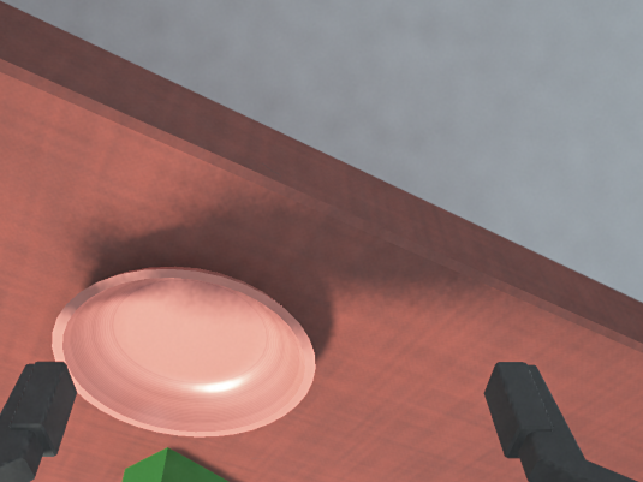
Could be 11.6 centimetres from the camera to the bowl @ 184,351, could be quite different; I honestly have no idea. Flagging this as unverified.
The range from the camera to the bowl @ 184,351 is 17.6 centimetres.
